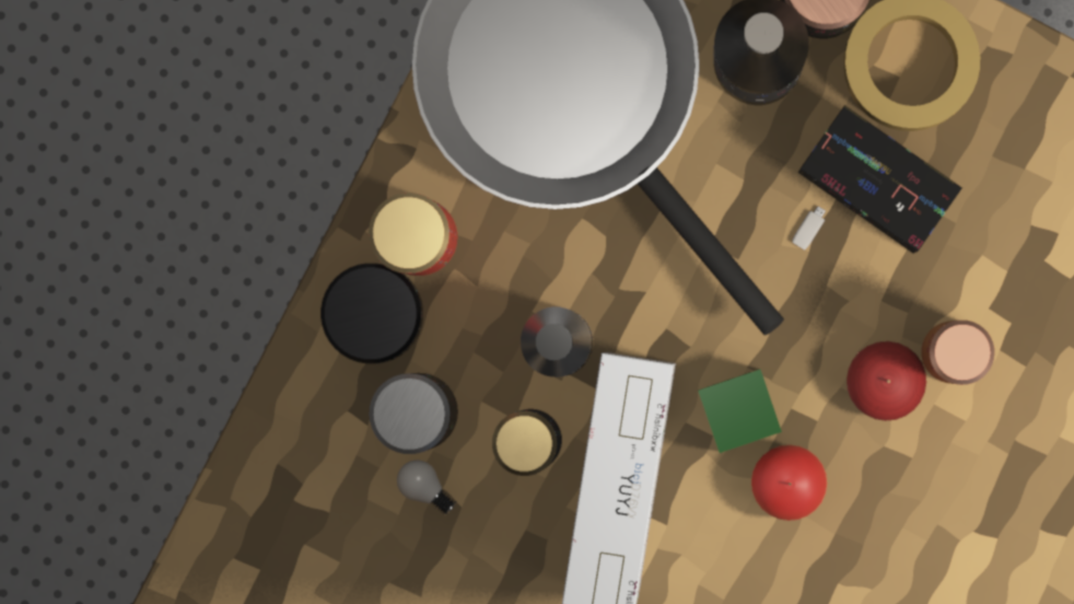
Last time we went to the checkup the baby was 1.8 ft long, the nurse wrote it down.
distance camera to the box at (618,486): 10.1 ft
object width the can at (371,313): 0.3 ft
